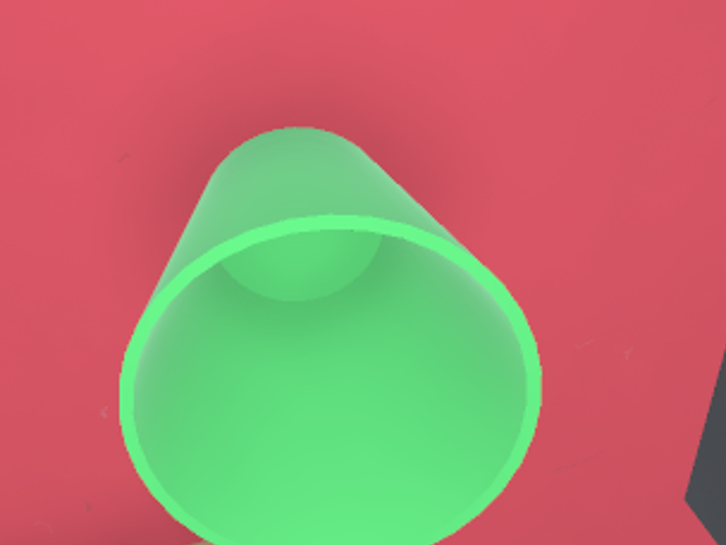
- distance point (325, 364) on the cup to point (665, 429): 14 centimeters
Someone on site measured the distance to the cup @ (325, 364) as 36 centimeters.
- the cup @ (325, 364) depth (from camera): 36 centimeters
